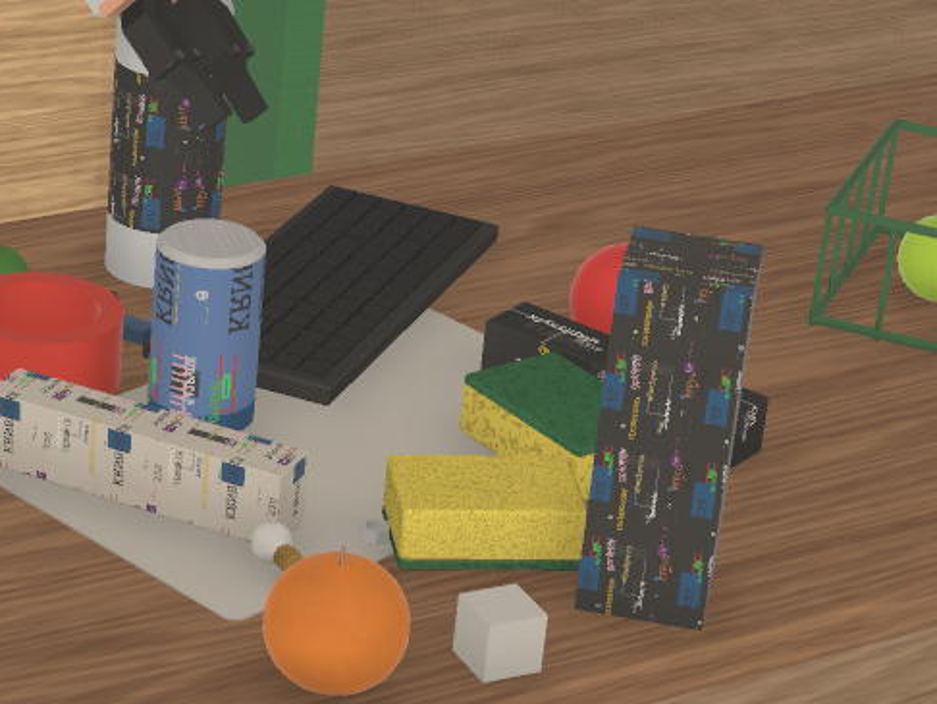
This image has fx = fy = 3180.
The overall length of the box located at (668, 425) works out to 22 cm.
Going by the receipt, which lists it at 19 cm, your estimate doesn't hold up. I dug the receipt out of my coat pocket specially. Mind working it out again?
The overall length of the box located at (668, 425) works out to 19 cm.
